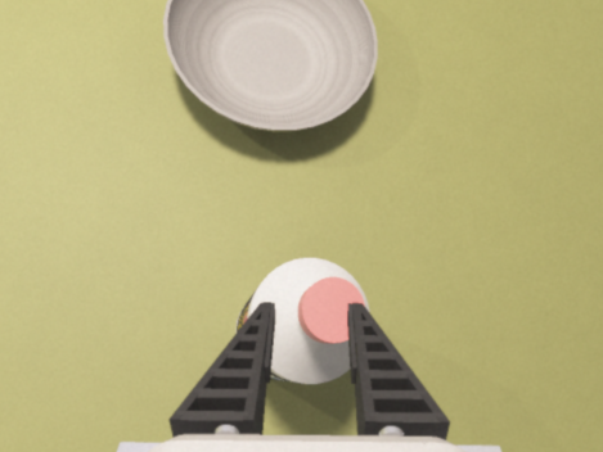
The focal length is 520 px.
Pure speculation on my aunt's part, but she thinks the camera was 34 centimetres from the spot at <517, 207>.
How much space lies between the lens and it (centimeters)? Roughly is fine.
47 centimetres
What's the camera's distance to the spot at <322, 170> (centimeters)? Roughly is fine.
44 centimetres
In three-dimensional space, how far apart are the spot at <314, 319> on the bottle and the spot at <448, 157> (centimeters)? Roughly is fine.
28 centimetres
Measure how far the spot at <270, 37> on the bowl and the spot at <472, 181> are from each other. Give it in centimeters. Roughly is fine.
22 centimetres
